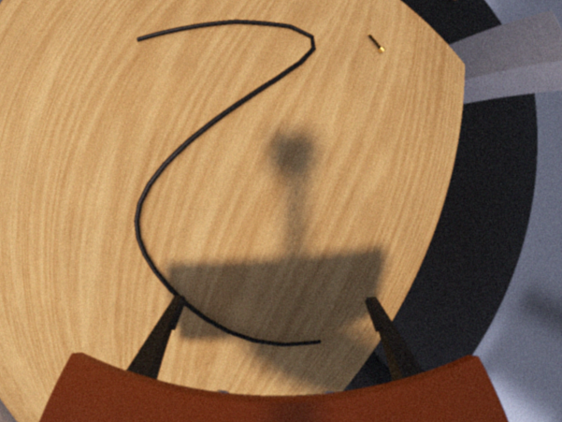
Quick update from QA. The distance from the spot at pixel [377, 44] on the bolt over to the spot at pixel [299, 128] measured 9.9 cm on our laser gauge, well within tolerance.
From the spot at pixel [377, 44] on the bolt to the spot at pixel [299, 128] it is 9.9 cm.
